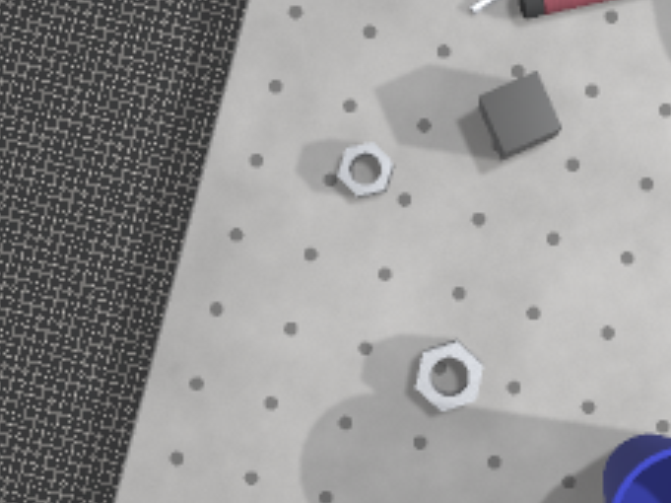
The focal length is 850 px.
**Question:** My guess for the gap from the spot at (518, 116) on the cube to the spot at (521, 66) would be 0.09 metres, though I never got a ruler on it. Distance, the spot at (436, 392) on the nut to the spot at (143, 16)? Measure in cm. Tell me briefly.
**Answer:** My estimate is 85.6 cm.

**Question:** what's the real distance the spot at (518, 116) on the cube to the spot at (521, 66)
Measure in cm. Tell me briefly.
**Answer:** They're about 4.6 cm apart.

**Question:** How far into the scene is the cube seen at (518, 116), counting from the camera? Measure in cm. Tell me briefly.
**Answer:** Approximately 41.8 cm.

